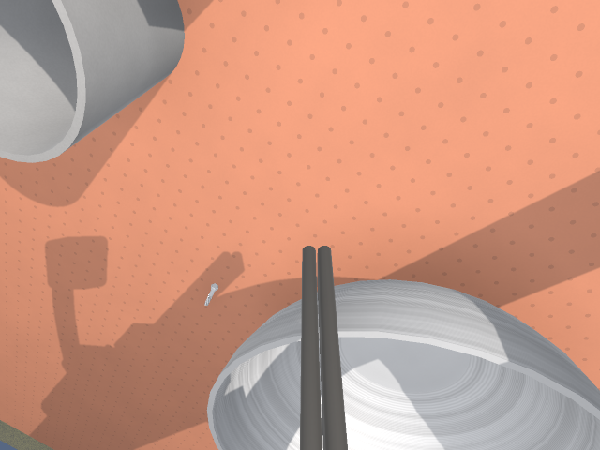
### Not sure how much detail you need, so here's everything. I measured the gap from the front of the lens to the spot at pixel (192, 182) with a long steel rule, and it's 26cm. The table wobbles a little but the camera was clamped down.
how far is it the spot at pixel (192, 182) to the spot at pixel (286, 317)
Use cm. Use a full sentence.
Taking depth into account, the spot at pixel (192, 182) and the spot at pixel (286, 317) are 12.2 centimetres apart.

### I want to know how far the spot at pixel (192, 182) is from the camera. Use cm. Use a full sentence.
Seen from the camera, the spot at pixel (192, 182) lies at a depth of 26 centimetres.

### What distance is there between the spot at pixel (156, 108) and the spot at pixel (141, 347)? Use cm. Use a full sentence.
The Euclidean distance from the spot at pixel (156, 108) to the spot at pixel (141, 347) measures 26.1 centimetres.

